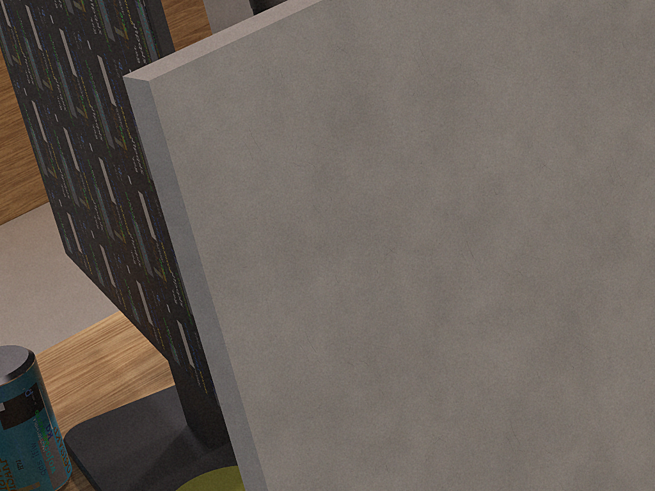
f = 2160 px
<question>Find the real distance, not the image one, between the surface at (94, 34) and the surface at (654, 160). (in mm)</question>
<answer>That's roughly 516 mm.</answer>
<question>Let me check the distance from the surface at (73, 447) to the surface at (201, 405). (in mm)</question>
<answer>Roughly 137 mm in a straight line.</answer>
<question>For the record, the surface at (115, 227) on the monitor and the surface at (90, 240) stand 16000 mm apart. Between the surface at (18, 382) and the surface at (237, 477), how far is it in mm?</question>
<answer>It's about 318 mm.</answer>
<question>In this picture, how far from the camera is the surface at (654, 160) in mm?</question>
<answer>1076 mm from the camera.</answer>
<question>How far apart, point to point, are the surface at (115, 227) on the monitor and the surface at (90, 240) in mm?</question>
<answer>I think there's been a mix-up: it looks like 129 mm, not 16000 mm.</answer>
